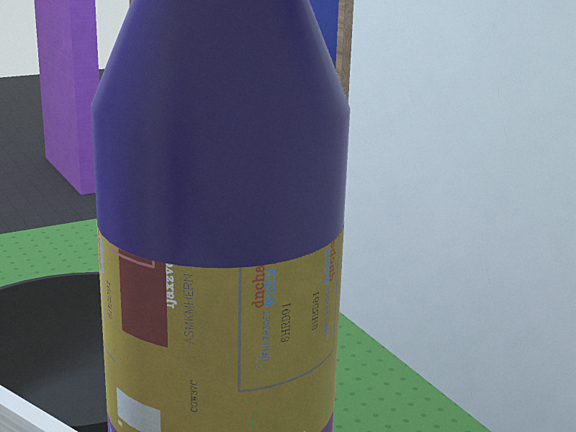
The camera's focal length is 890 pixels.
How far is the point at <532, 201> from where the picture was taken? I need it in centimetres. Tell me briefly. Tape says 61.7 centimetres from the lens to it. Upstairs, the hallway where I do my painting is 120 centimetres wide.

Depth: 61.7 centimetres.

